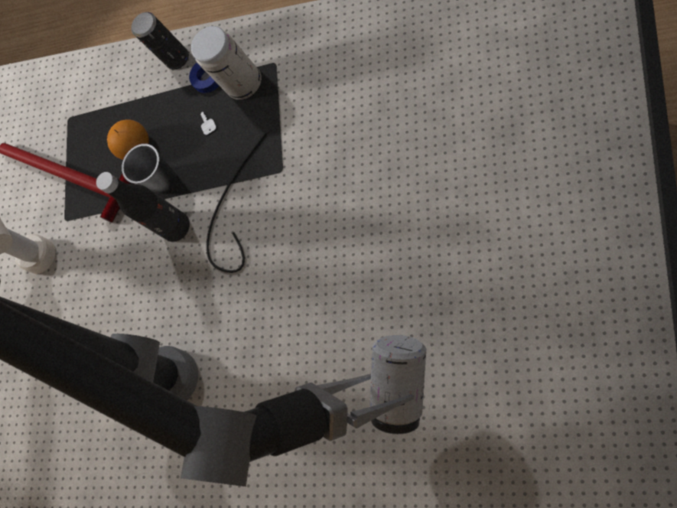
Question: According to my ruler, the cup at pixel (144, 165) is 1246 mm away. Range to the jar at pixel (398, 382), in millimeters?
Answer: 918 mm

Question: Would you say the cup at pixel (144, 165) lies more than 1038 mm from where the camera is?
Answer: Yes

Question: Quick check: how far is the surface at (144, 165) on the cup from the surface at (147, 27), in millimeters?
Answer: 197 mm

